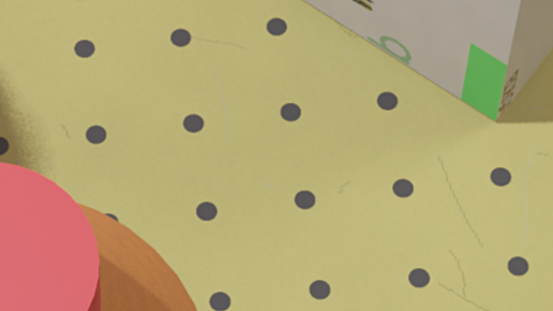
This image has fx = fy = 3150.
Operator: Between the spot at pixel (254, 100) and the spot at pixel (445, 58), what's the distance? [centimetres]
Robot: approx. 3.6 cm
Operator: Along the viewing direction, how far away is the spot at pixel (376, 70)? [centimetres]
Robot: approx. 57.2 cm
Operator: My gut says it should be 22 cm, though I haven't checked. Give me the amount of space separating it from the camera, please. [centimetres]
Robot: approx. 57.2 cm
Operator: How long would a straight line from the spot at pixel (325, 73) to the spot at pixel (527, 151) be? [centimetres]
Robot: approx. 3.9 cm
